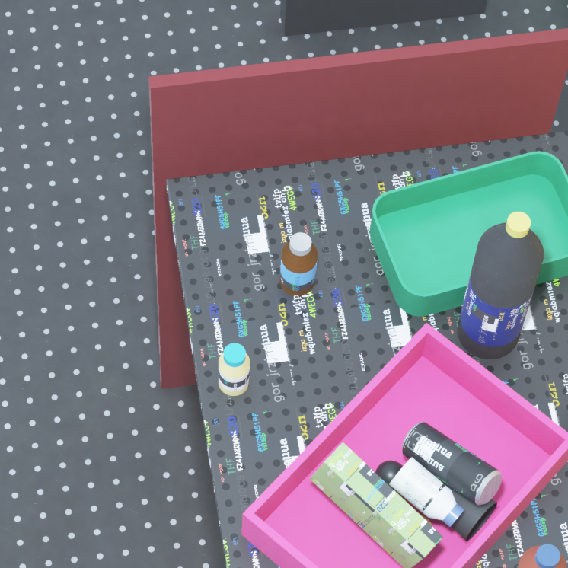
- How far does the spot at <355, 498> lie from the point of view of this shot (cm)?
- About 261 cm.
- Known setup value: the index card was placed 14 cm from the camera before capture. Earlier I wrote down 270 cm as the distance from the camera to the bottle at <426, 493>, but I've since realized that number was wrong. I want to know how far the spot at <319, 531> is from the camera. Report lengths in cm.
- Its depth is about 271 cm.
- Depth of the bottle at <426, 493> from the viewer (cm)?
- I'd estimate 264 cm.
